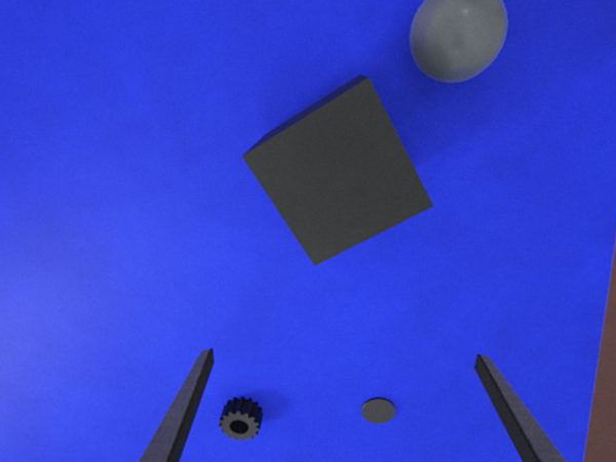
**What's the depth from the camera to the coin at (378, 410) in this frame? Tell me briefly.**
Somewhere near 24.5 centimetres.

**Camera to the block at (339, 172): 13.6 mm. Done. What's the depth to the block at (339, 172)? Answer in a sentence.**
I think there's been a mix-up: it looks like 13.6 centimetres, not 13.6 mm.

